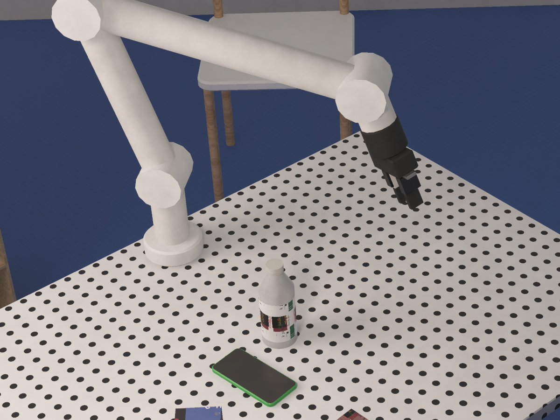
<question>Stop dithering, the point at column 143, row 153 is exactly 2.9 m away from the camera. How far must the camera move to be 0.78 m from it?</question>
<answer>Going by the figure you gave, it's 2.12 m.</answer>
